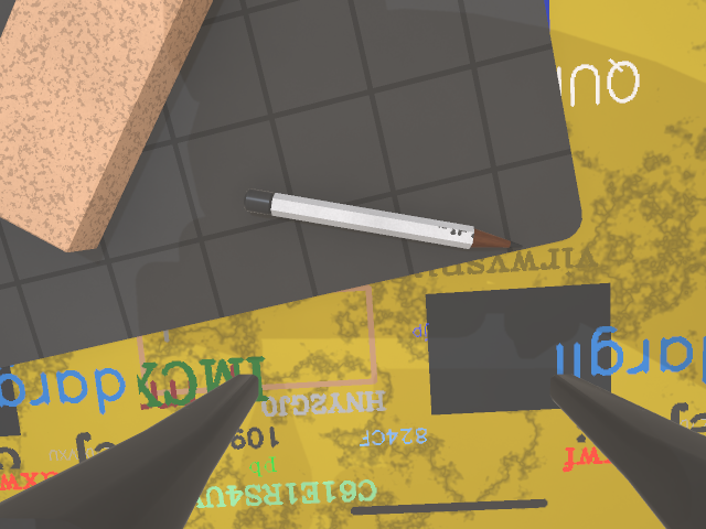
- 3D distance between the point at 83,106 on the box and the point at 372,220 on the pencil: 11 centimetres.
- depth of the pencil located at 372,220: 18 centimetres.
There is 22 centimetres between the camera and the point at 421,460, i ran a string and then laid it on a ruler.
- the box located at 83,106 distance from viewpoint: 18 centimetres.
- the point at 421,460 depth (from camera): 22 centimetres.
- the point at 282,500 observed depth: 22 centimetres.
